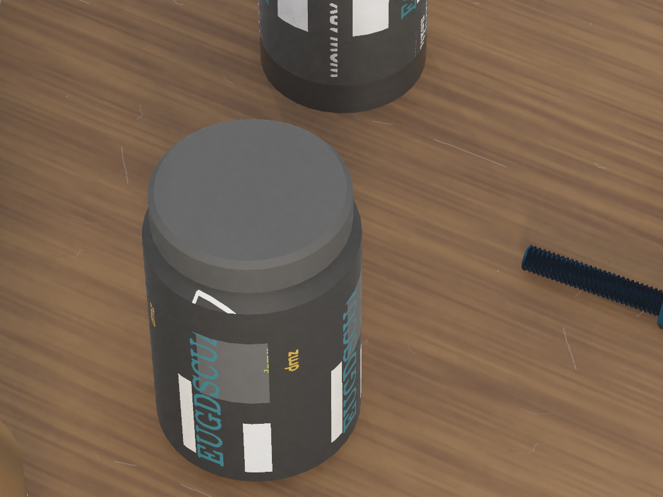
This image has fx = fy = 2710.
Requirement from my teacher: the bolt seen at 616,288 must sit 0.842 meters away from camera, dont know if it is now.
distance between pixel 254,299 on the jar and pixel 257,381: 0.037 meters
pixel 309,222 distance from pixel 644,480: 0.161 meters
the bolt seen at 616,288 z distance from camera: 0.963 meters
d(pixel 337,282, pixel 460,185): 0.165 meters
